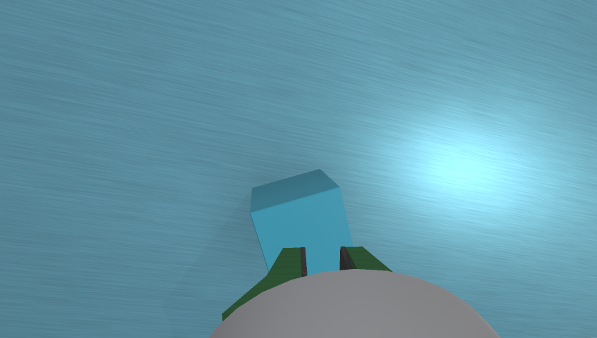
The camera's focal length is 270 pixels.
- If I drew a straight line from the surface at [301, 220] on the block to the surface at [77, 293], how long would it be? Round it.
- 15 centimeters
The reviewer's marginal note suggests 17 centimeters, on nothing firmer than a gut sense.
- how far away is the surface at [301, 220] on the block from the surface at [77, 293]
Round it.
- 15 centimeters
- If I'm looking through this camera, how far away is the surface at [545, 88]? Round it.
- 18 centimeters
